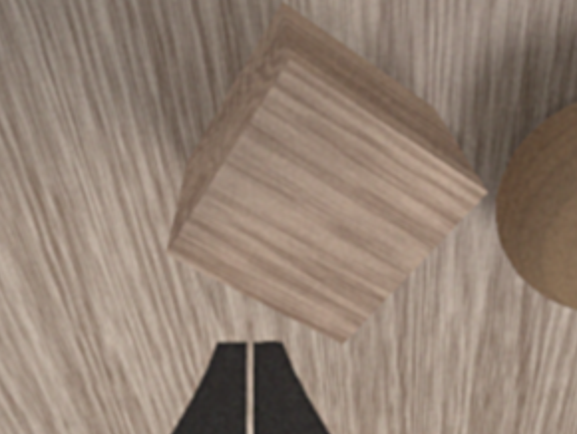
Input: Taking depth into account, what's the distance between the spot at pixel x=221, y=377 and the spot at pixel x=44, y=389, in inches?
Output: 6.3
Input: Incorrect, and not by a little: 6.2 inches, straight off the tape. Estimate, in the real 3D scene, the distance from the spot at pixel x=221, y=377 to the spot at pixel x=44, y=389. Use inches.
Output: 6.2
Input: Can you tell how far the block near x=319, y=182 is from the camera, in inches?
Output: 5.3
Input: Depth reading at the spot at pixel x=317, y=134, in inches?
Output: 5.1
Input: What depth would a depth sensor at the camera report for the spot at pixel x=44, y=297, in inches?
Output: 8.2
